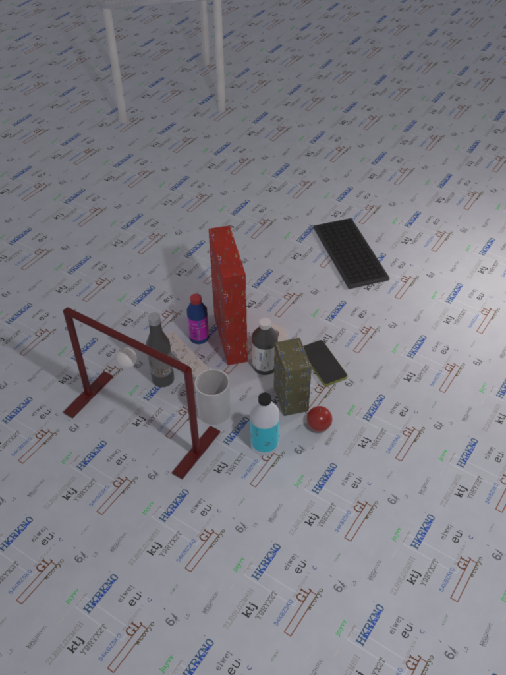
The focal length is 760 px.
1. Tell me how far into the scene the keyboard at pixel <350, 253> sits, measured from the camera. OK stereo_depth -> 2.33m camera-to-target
2.33m
